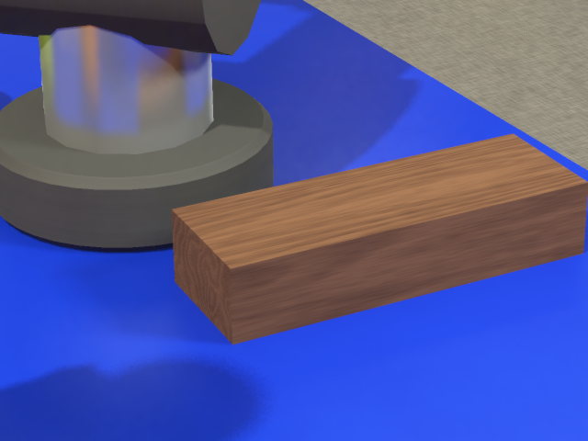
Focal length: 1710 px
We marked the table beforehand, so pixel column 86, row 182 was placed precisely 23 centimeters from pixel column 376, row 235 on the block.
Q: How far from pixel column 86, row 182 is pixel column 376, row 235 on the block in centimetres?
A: 23
